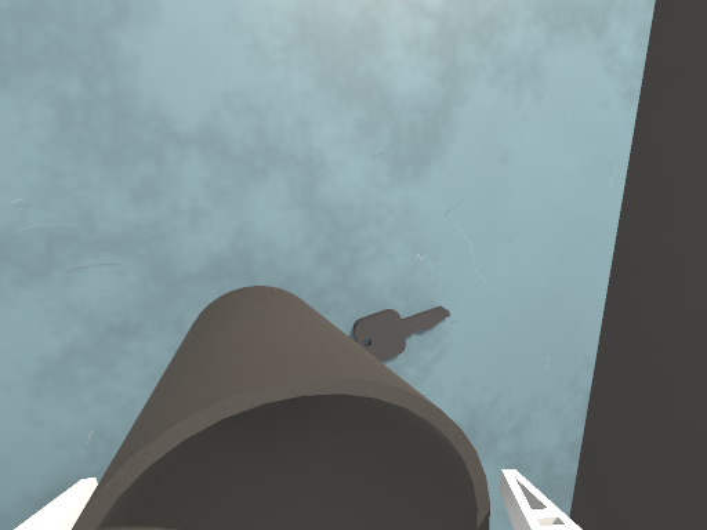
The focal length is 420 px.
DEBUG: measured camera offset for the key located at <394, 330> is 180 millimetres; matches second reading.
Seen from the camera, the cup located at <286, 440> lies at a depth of 152 millimetres.
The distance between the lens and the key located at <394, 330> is 180 millimetres.
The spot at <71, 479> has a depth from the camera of 156 millimetres.
